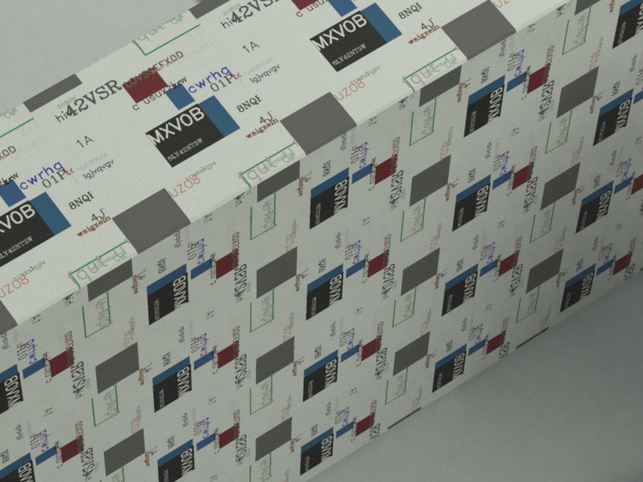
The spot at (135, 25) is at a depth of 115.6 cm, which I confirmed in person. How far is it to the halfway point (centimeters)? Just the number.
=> 57.8
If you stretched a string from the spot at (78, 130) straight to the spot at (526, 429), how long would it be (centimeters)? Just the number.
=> 28.2
